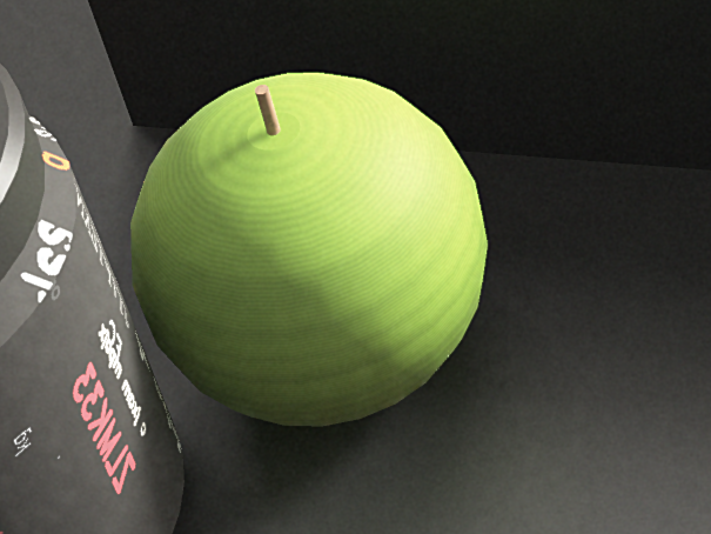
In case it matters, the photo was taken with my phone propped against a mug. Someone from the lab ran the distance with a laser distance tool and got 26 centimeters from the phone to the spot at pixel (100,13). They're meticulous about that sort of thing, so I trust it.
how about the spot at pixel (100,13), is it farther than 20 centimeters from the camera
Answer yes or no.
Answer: Yes
